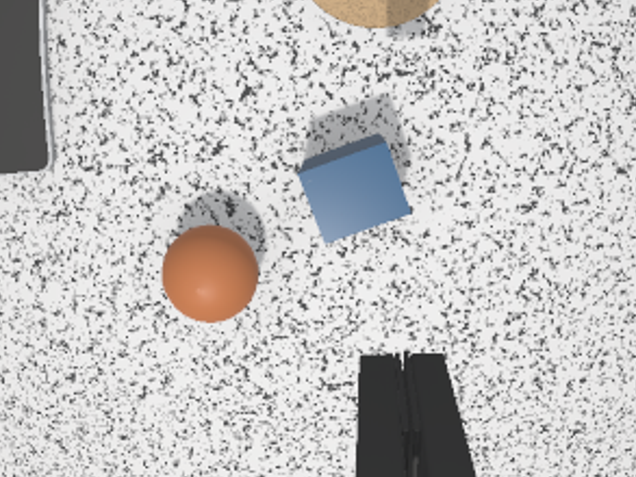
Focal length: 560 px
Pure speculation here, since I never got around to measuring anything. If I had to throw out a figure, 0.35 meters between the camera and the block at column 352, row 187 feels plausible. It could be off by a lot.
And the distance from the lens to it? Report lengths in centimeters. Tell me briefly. About 28 centimetres from the camera.
